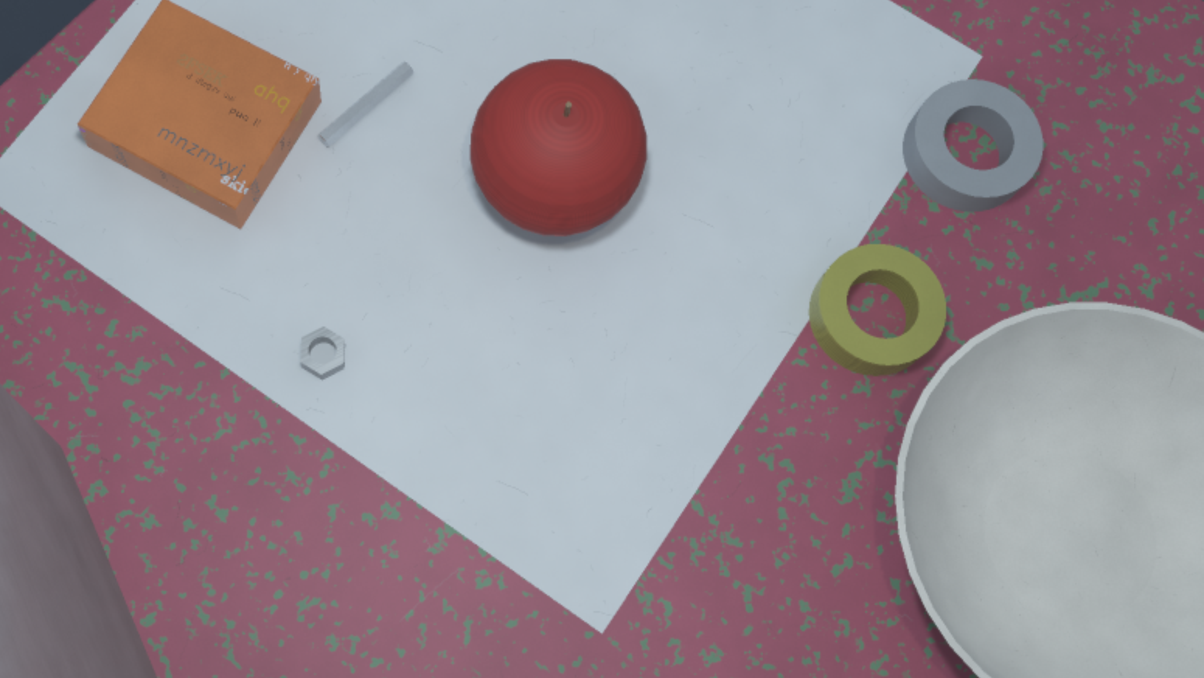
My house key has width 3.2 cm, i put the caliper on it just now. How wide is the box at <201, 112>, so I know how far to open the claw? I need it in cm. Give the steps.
Distance from the camera ≈ 72.1 cm
Opposite edges: (117, 66), (285, 157)
Size in the image = √((285 − 117)² + (157 − 66)²) = 191 px
Focal length ≈ 1580 px
Real size = distance from the camera × size in the image / focal length = 72.1 × 191 / 1580 = 8.7 cm
